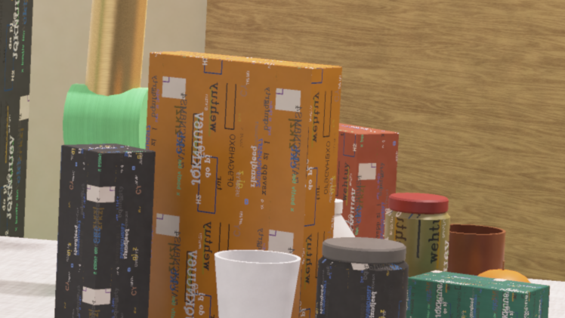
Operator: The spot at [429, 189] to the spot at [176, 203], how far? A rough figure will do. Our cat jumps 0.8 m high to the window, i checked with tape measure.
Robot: 3.5 m.
